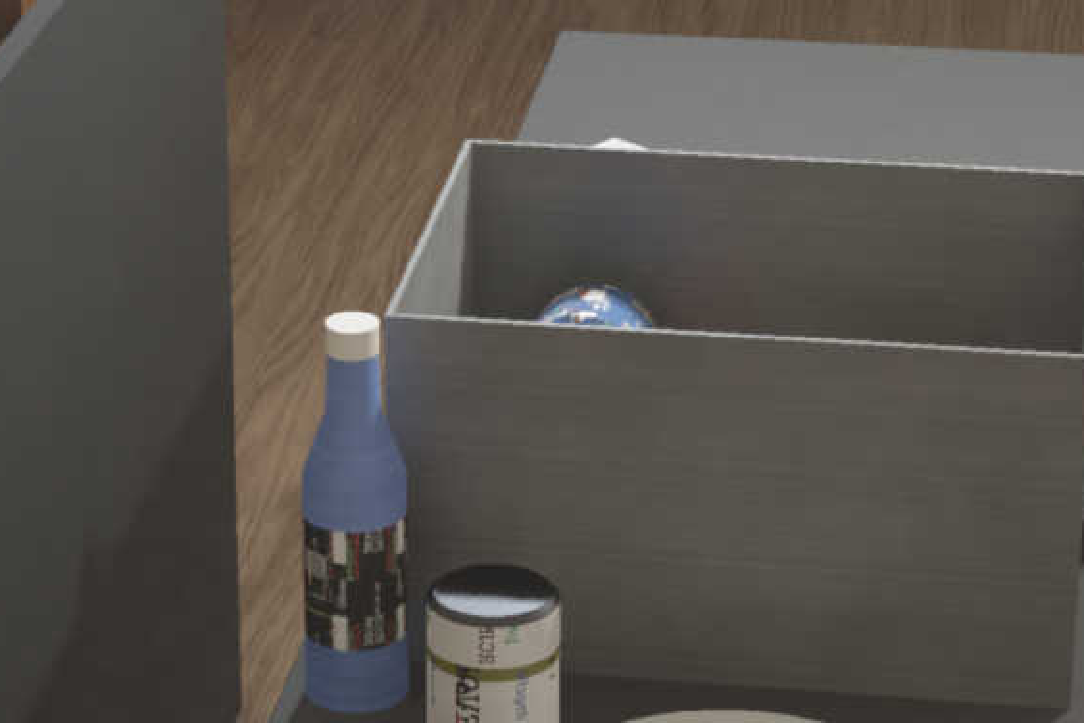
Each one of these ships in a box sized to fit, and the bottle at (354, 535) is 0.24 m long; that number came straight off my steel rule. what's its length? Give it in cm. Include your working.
Physical span = 24.0 cm (as stated)
Answer: 24.0 cm
